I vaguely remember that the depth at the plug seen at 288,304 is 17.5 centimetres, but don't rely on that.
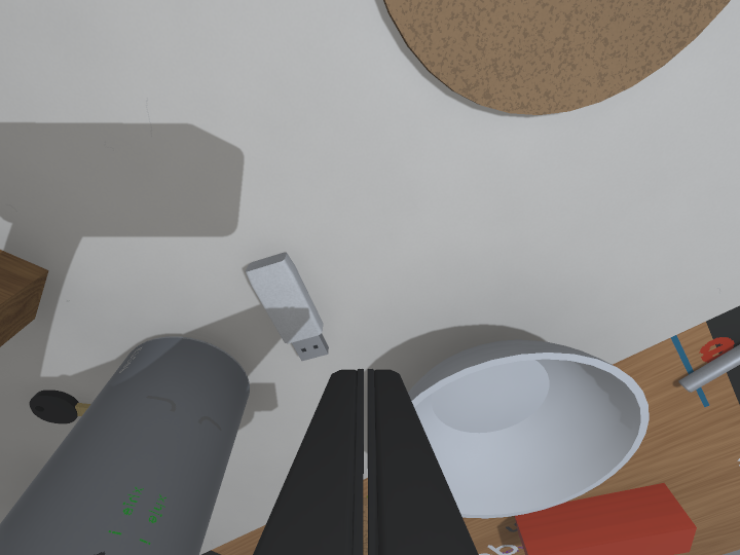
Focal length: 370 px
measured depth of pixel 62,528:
8.8 centimetres
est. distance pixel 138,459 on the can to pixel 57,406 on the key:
9.9 centimetres
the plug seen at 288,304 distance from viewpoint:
13.7 centimetres
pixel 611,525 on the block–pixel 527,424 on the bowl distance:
10.3 centimetres
